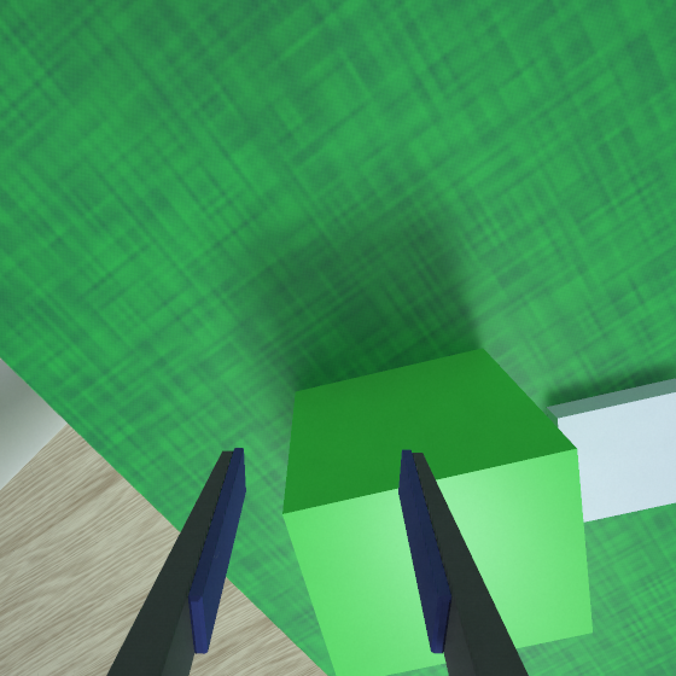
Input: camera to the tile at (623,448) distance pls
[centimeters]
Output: 19 cm
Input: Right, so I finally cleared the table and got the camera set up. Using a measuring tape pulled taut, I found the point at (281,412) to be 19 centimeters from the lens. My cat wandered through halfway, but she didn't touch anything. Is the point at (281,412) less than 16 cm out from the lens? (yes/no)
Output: no
